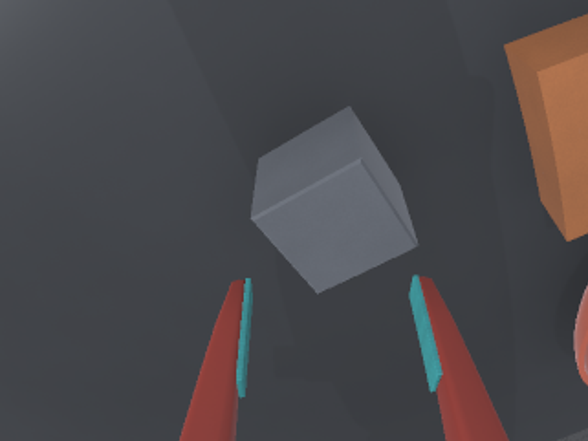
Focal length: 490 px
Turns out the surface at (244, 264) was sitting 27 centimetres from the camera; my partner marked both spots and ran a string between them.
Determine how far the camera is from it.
27 centimetres.
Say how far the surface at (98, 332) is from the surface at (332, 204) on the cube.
21 centimetres.
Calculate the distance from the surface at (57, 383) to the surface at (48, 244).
15.6 centimetres.
